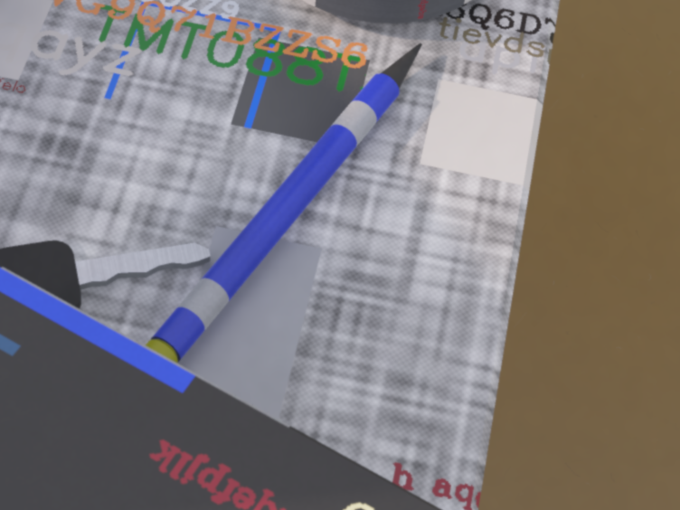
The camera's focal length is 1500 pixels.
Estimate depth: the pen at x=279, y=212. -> The pen at x=279, y=212 sits 37.4 cm from the camera.
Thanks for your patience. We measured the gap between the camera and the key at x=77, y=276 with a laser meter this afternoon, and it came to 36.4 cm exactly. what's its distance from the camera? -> The distance from the camera to the key at x=77, y=276 is 36.4 cm.
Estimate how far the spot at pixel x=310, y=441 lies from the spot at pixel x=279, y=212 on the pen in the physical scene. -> From the spot at pixel x=279, y=212 on the pen to the spot at pixel x=310, y=441 it is 12.5 cm.
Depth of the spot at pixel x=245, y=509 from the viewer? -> The depth at the spot at pixel x=245, y=509 is 24.8 cm.
